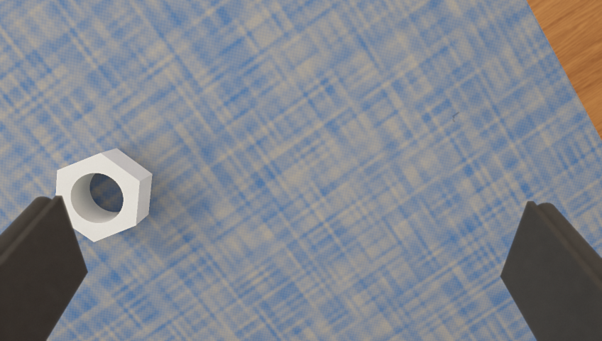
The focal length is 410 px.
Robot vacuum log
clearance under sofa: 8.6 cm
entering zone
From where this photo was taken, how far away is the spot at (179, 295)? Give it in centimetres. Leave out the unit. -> 19.2
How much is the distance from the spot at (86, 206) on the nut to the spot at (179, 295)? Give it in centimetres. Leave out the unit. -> 5.8
